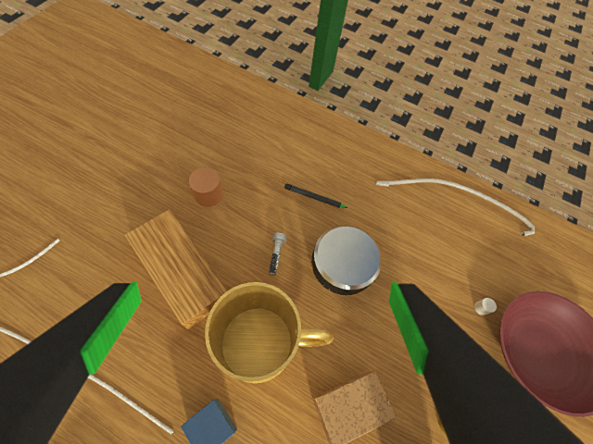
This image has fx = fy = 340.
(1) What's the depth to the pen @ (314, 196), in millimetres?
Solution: 477 millimeters.
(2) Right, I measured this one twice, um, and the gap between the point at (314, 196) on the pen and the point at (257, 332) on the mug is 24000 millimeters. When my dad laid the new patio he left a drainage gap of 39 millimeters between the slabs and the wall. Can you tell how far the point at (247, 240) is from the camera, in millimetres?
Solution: 447 millimeters.
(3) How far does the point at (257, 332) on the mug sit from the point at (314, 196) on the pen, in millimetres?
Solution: That 24000 millimeters doesn't fit this picture. I'd estimate 199 millimeters.
